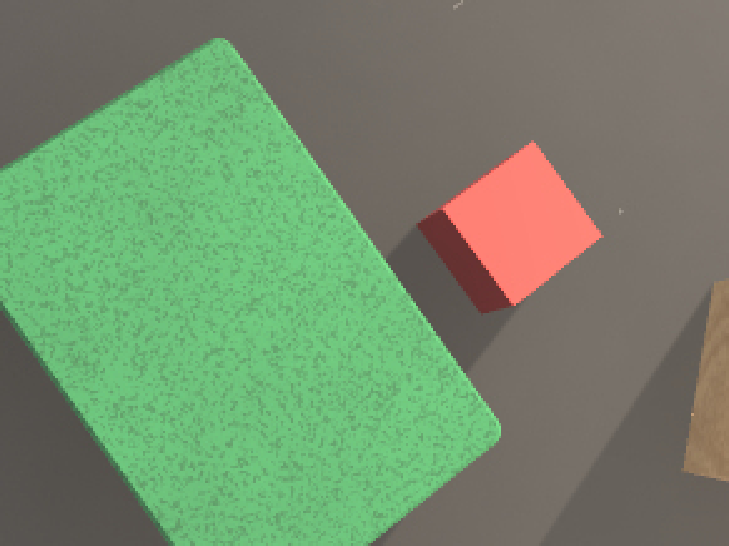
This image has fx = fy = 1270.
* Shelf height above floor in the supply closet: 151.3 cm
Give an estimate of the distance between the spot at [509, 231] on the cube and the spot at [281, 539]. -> About 8.7 cm
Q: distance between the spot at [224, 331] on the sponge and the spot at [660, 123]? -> About 13.7 cm
